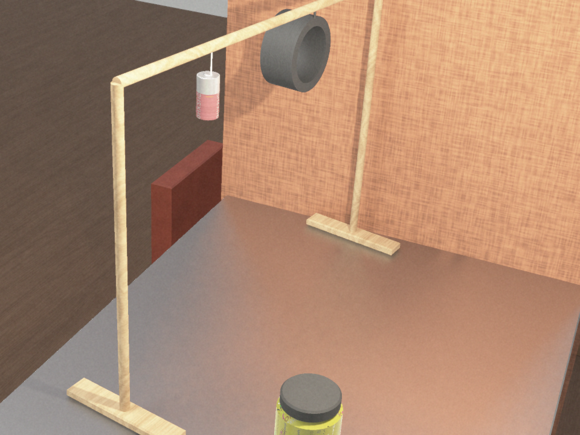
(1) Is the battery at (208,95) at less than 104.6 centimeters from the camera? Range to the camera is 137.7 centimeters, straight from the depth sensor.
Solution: No.
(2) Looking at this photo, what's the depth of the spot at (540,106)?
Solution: 178 centimeters.
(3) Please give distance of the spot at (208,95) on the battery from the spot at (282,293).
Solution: 54.8 centimeters.
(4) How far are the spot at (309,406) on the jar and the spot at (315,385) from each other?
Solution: 4.6 centimeters.
